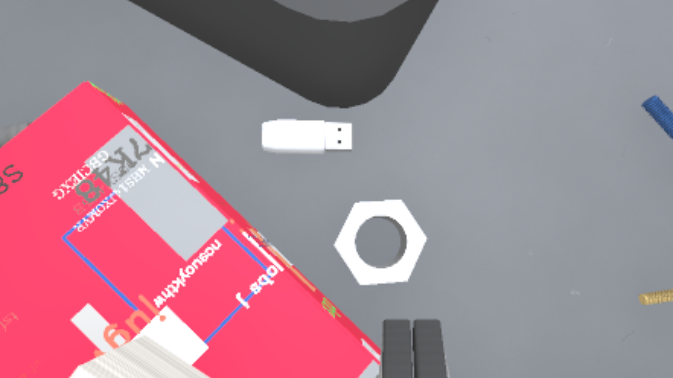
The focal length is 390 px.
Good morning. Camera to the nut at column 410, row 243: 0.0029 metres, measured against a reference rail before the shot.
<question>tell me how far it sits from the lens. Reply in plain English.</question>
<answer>I think there's been a mix-up: it looks like 0.154 metres, not 0.0029 metres.</answer>
